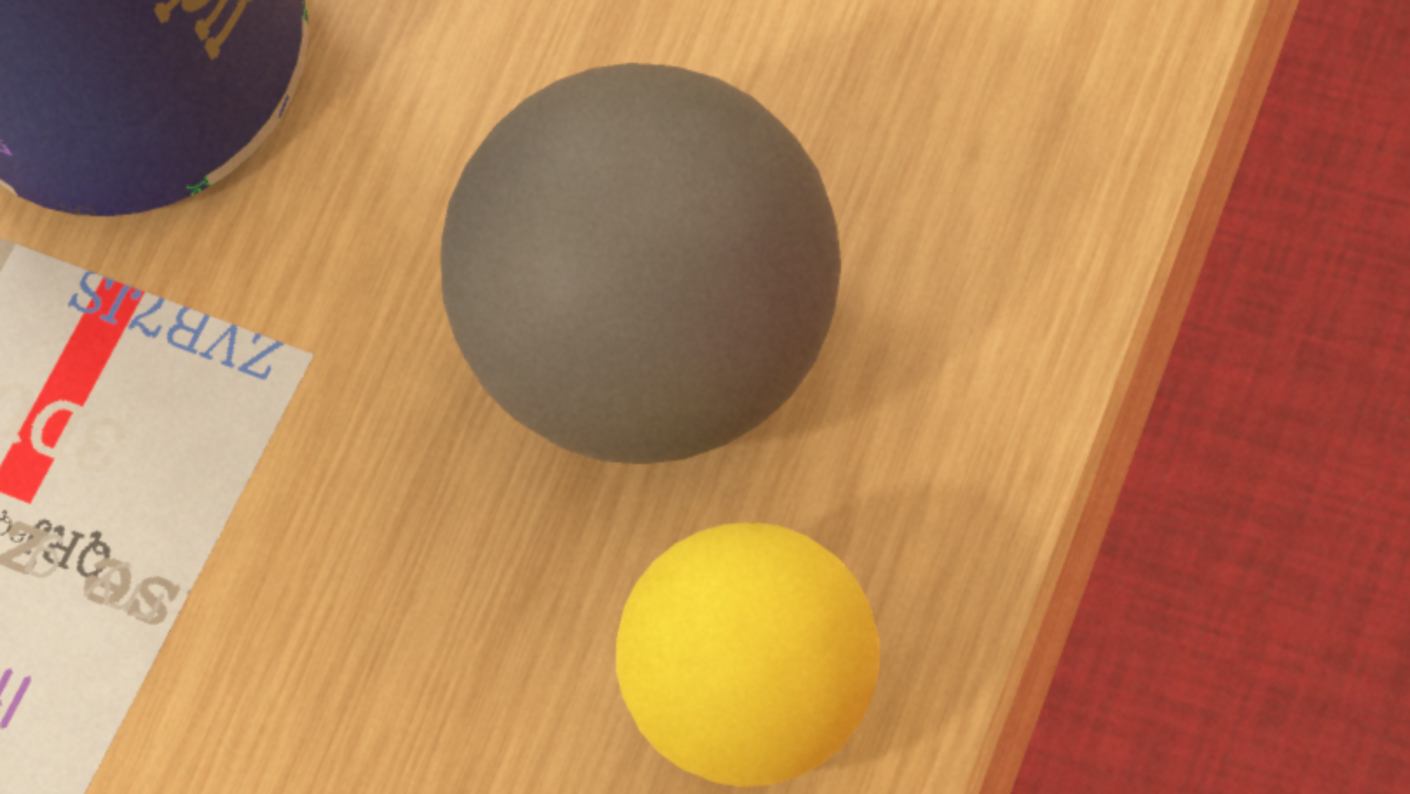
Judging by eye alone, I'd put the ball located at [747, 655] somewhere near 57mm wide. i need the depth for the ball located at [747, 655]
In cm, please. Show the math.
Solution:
True size ≈ 4.2 cm
Edges: (631, 713), (865, 596)
Apparent size = √((865 - 631)² + (713 - 596)²) = 262 px
Focal length ≈ 3970 px
Distance from the camera = focal length · true size / apparent size = 3970 · 4.2 / 262 = 63.6 cm
